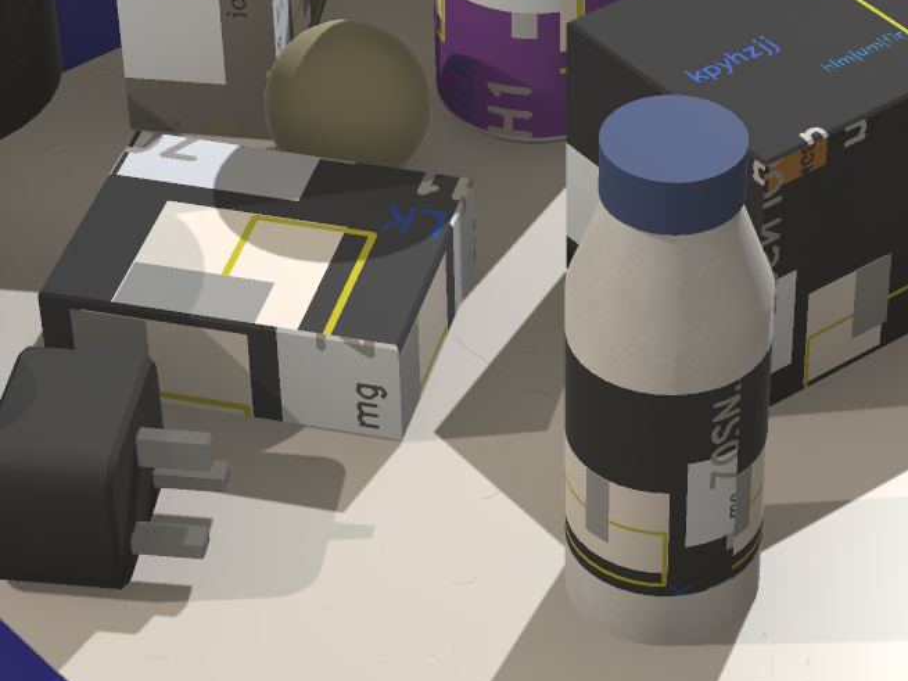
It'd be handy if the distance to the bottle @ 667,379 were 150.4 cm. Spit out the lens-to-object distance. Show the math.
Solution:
True size ≈ 4.3 cm
Endpoints: (565, 367), (770, 373)
Apparent size = √((770 - 565)² + (373 - 367)²) = 205 px
Focal length ≈ 3180 px
Depth = focal length × true size / apparent size = 3180 × 4.3 / 205 = 66.7 cm
